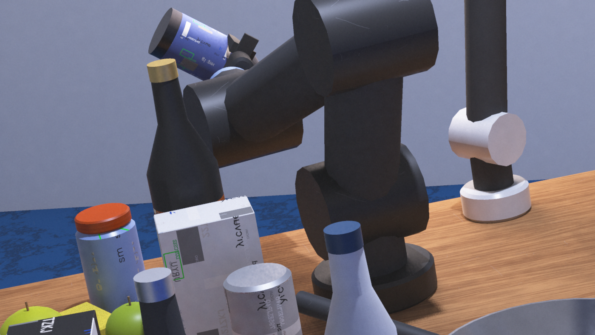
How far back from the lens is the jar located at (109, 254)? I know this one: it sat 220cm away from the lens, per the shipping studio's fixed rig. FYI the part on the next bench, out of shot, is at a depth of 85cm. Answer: 220cm.
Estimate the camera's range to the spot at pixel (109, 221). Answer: 219cm.
